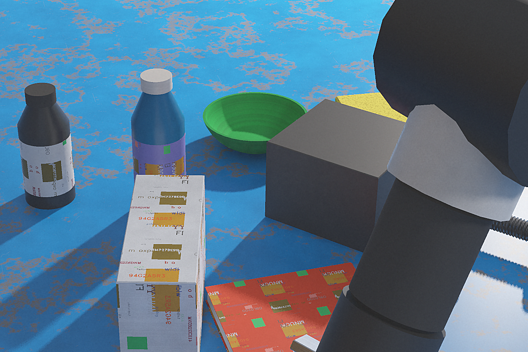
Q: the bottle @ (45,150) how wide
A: 2 in
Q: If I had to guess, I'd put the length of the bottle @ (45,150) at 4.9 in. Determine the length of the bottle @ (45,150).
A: 5.1 in
